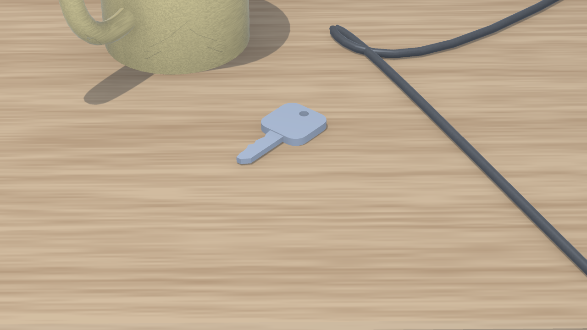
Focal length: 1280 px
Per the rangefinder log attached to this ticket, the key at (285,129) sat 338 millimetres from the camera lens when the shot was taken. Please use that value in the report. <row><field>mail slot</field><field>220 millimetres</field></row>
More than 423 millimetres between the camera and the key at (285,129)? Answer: nope
